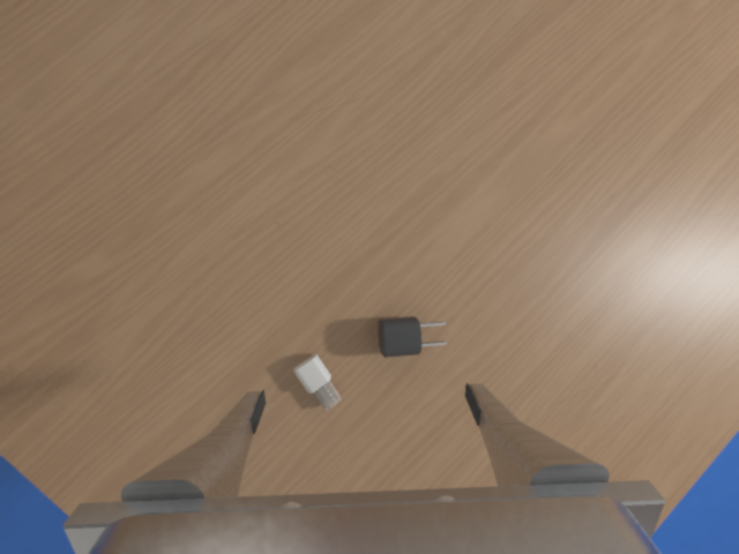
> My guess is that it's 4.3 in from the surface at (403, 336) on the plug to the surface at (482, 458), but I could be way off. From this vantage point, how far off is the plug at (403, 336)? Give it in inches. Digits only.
8.7
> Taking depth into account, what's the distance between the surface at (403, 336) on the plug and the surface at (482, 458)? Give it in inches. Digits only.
4.4
